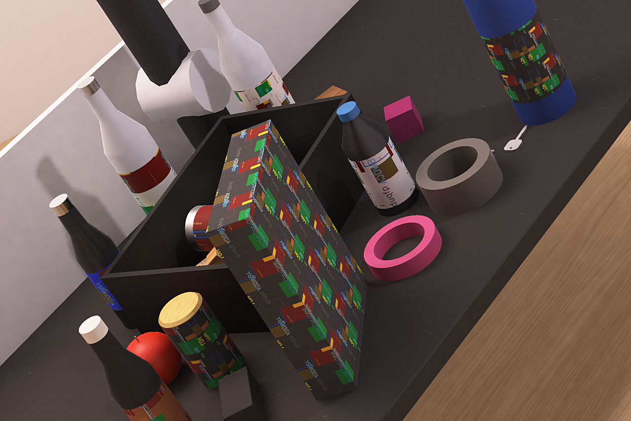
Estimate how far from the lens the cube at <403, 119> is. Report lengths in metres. That's 2.03 m.
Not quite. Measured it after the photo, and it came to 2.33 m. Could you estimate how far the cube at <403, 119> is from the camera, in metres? 2.33 m, going by the figure you gave.
